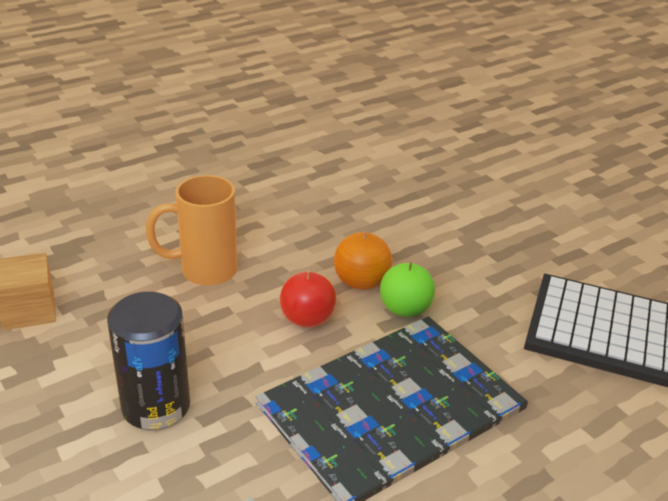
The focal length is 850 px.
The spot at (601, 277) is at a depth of 1.024 m.
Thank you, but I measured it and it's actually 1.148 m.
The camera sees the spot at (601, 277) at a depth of 1.148 m.
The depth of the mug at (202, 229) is 1.048 m.
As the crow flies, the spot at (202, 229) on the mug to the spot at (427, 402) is 0.348 m.
